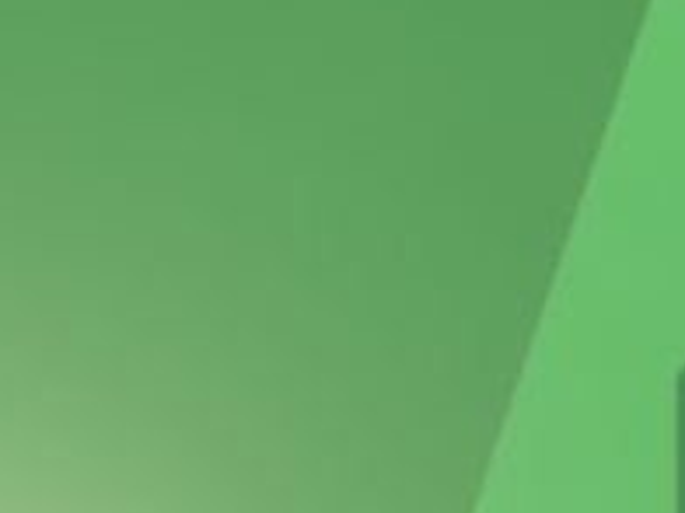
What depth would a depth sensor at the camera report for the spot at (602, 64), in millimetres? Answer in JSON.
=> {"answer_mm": 176}
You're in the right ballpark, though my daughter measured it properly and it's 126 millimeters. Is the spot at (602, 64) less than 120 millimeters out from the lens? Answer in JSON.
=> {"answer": false}
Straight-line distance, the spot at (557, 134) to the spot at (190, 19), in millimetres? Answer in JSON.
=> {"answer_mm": 28}
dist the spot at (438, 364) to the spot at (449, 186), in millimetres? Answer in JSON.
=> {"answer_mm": 13}
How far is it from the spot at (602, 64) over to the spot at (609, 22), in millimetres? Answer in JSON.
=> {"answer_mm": 3}
